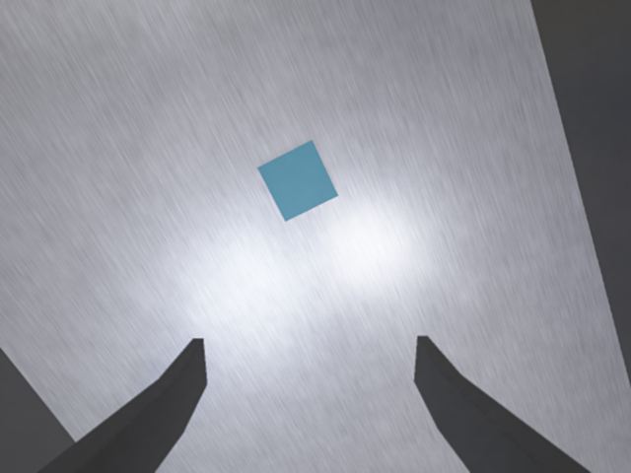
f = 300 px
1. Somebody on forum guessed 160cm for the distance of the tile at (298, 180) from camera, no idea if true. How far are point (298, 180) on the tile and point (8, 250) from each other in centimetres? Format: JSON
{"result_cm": 38.9}
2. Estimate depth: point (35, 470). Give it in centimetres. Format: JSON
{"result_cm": 121.6}
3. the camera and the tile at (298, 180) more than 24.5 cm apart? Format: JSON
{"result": true}
